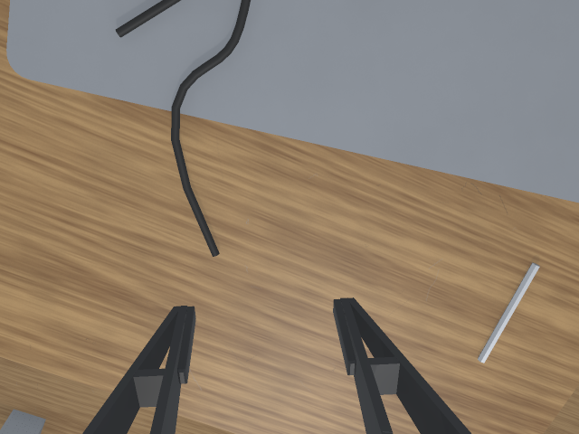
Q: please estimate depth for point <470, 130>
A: 32.3 centimetres.
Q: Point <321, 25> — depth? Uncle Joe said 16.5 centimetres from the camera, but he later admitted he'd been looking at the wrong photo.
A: 29.7 centimetres.
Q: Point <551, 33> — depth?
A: 30.9 centimetres.
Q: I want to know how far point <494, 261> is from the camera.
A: 35.4 centimetres.
